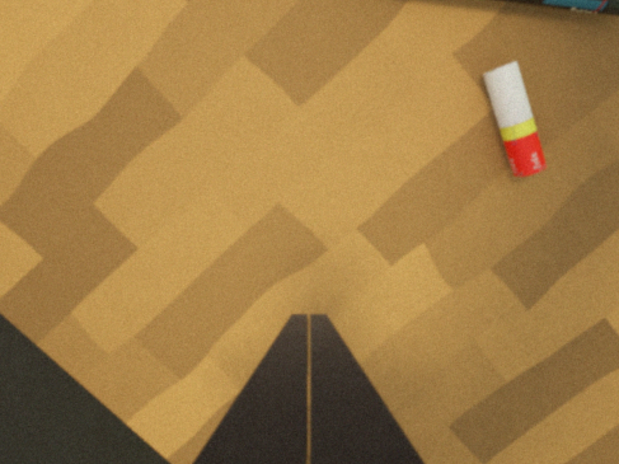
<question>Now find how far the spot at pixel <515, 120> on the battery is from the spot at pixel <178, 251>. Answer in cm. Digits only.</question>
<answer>16.9</answer>
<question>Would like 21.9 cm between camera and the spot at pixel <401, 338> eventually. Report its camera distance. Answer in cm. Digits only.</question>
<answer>23.8</answer>
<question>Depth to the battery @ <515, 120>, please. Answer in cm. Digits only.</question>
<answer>19.8</answer>
